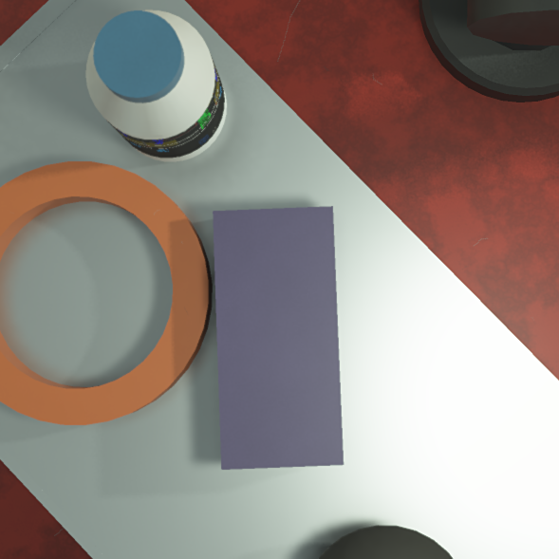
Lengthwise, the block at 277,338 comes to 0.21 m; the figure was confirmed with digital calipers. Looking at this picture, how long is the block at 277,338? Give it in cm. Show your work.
Real size = 21.0 cm, as given
No estimate is needed, so the answer is 21.0 cm.
